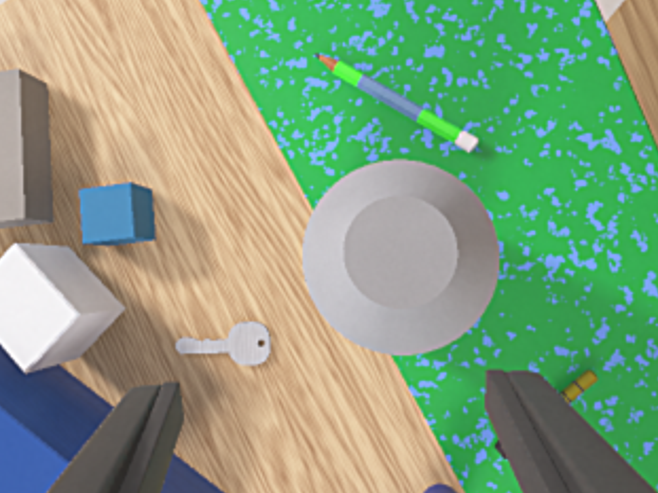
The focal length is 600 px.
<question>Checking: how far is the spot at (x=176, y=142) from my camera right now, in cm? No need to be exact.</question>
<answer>33 centimeters</answer>
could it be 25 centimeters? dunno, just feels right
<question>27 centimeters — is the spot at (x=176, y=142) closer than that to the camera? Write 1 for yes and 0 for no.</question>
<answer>0</answer>
